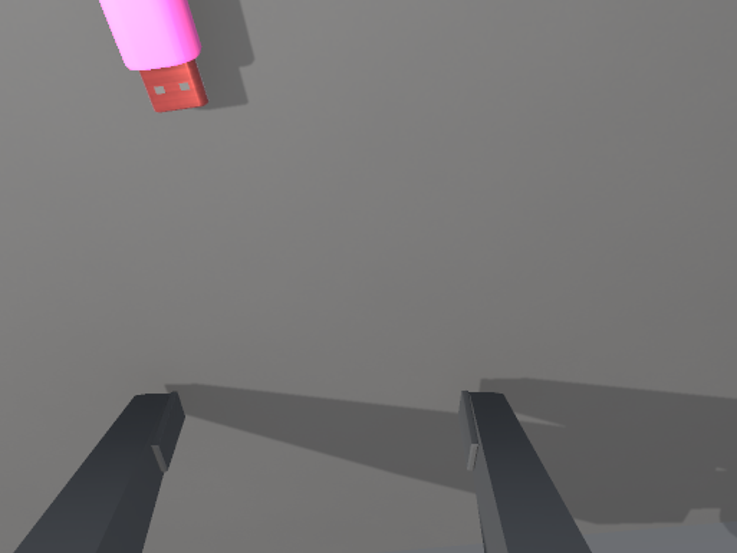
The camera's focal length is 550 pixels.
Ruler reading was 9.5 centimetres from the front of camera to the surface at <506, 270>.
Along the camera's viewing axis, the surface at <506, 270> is 9.5 centimetres out.
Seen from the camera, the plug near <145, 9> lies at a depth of 6.1 centimetres.
